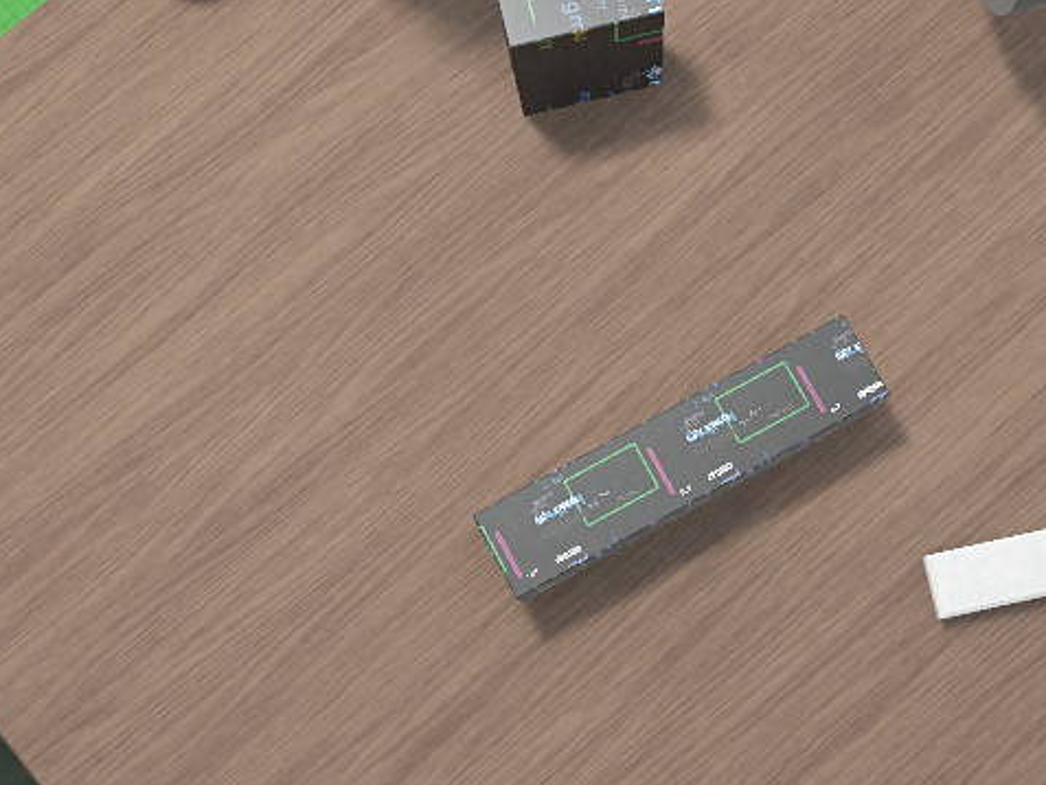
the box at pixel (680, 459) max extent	19.2 centimetres
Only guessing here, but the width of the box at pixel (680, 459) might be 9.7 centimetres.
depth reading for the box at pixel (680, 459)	70.2 centimetres
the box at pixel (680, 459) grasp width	4.4 centimetres
